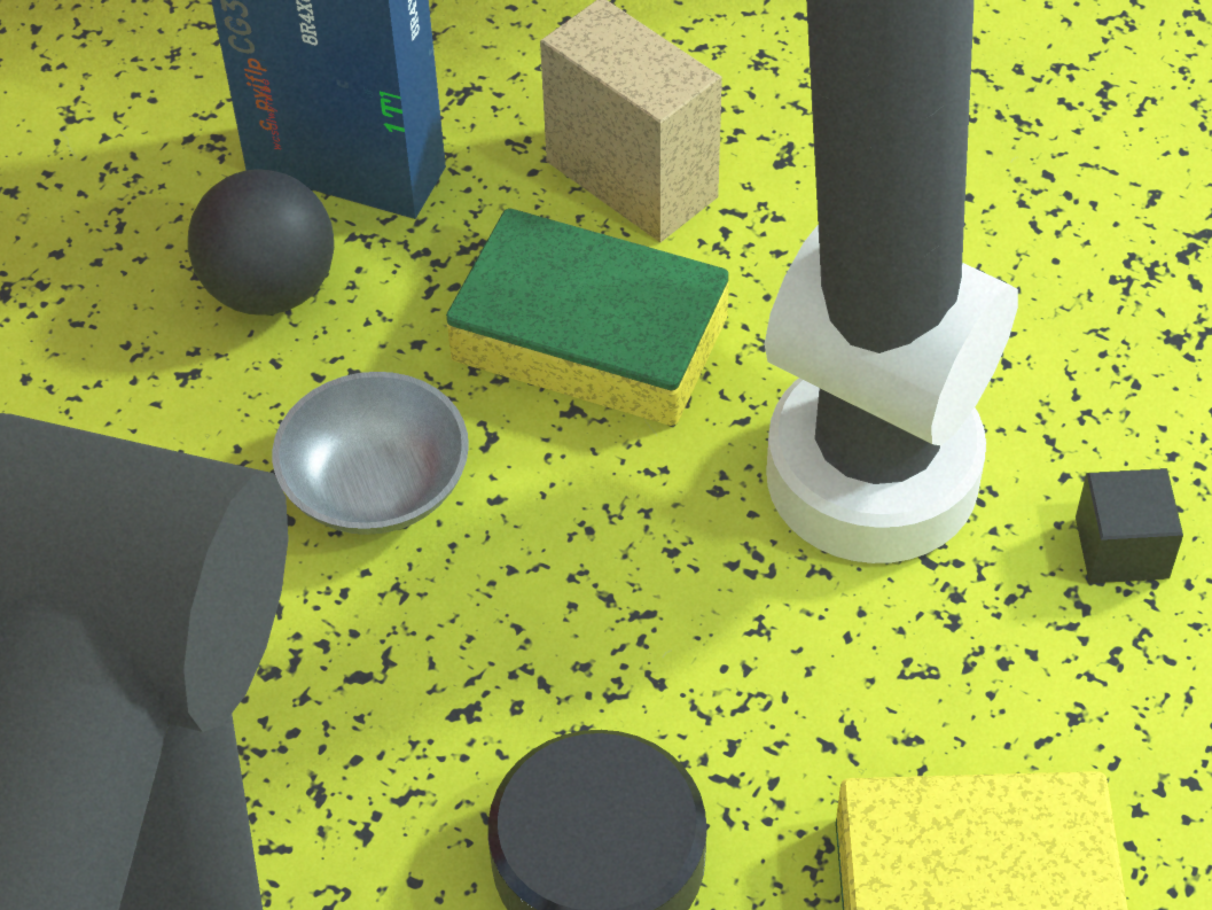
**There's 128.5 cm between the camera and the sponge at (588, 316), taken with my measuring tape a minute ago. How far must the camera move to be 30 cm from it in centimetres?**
98.5

